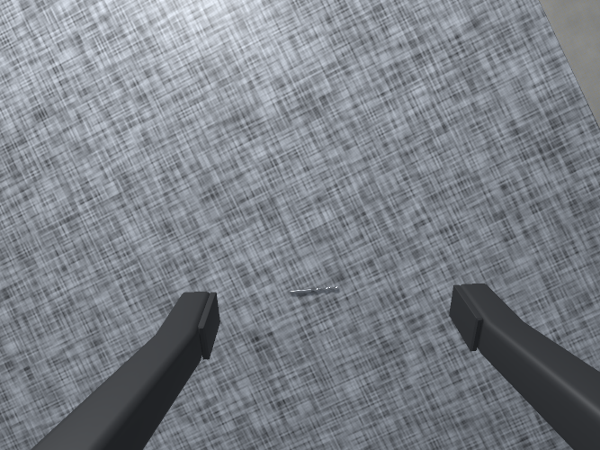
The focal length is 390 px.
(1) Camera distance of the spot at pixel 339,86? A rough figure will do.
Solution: 41 cm
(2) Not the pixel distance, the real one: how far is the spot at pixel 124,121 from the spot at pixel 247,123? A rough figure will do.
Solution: 13 cm
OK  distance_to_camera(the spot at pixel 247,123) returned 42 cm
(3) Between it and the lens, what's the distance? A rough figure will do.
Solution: 42 cm
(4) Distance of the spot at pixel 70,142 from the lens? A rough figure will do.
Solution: 43 cm
